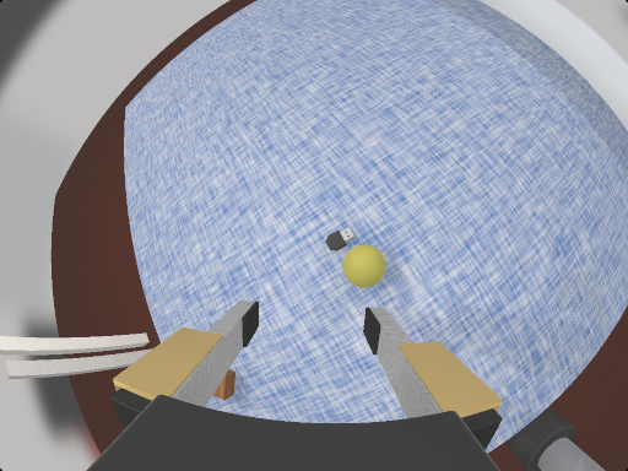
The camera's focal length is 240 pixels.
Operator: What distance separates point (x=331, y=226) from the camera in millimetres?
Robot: 277
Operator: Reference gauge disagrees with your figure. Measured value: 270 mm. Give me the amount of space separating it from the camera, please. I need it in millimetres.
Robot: 270
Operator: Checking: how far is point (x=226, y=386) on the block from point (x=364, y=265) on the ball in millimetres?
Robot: 223
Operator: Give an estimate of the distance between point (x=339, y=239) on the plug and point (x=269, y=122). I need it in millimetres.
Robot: 209
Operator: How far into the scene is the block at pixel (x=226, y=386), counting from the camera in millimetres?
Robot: 244
